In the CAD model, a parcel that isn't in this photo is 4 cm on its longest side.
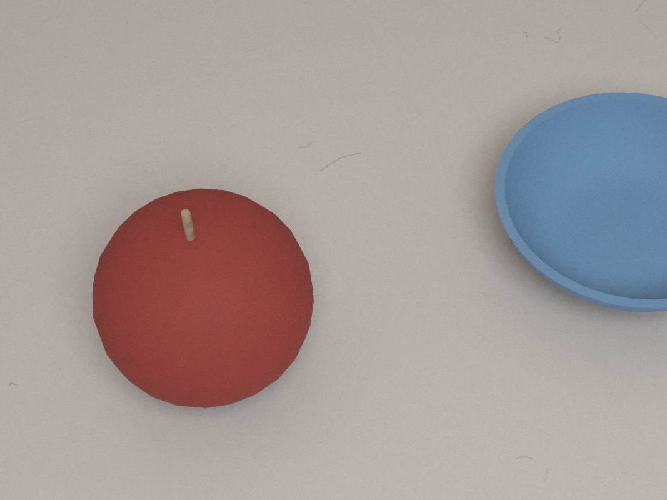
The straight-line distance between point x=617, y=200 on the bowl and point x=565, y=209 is 1.7 cm.
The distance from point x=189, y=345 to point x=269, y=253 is 3.3 cm.
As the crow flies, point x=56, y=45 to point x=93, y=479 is 17.8 cm.
